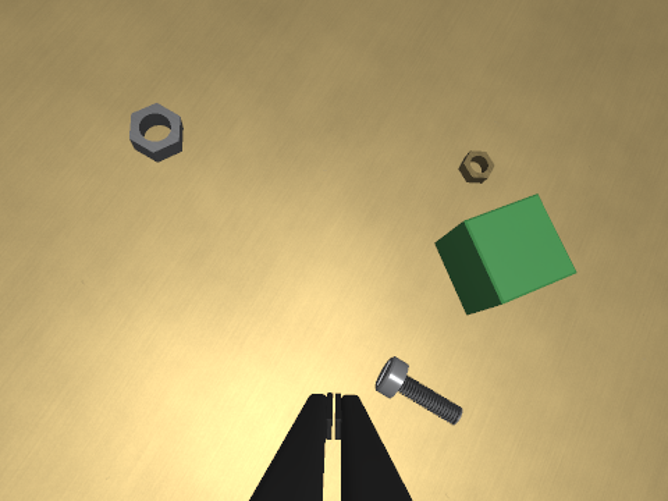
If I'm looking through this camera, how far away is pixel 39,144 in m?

0.209

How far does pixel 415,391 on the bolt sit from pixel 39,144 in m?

0.18

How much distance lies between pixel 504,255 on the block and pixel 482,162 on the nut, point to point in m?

0.061

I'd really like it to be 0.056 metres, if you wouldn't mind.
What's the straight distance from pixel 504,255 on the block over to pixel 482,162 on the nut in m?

0.061

